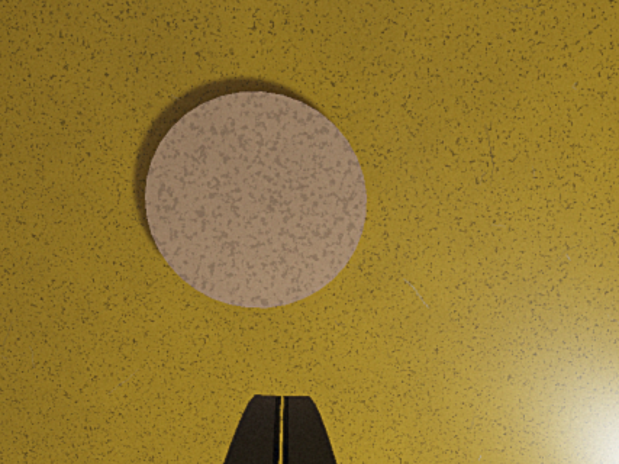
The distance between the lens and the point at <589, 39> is 0.23m.
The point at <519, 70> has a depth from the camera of 0.23m.
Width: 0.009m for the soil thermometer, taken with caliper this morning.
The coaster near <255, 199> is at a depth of 0.24m.
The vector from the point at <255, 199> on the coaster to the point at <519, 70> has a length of 0.13m.
